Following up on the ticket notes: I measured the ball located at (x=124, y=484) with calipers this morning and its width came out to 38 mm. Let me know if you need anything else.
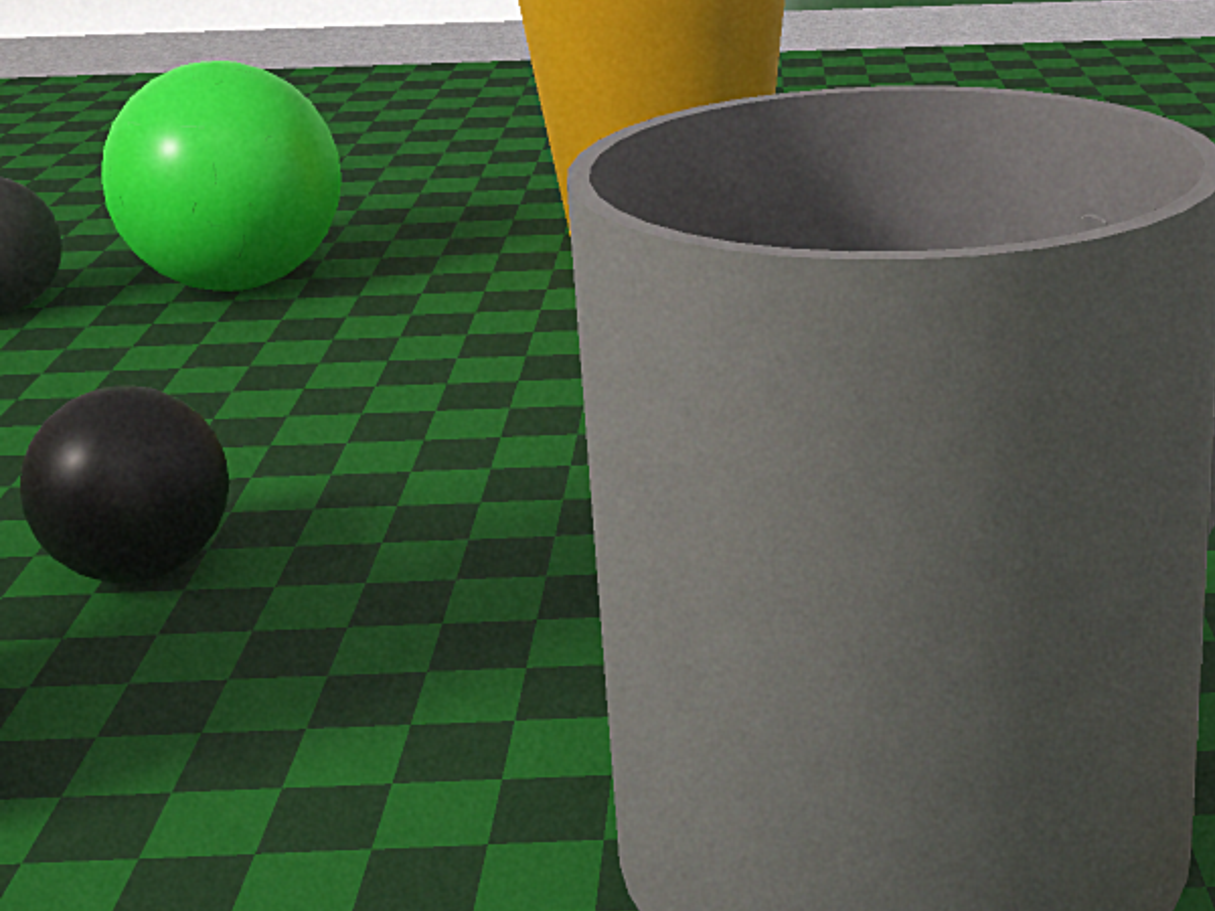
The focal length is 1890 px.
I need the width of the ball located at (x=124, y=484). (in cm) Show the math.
Real size ≈ 3.8 cm (given)
Answer: 3.8 cm
